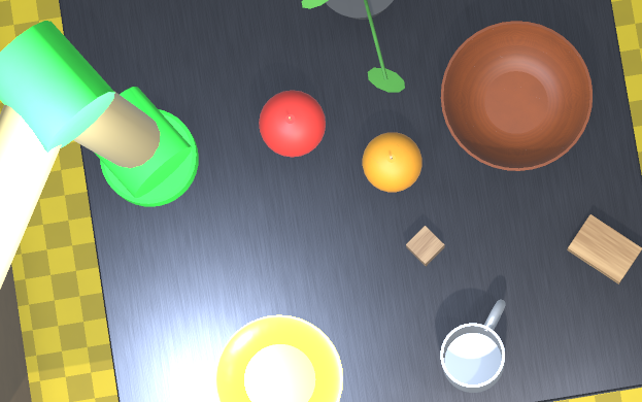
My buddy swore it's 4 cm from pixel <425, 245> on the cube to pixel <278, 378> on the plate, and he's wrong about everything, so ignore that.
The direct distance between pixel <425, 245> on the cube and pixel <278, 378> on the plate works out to 22 cm.
